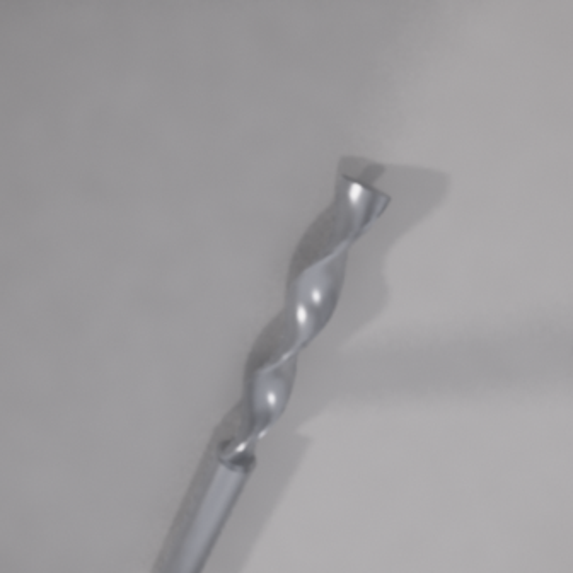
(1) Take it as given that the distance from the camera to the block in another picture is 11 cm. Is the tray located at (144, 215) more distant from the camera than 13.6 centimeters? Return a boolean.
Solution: false
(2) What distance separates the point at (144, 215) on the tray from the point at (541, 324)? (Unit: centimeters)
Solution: 6.9 centimeters
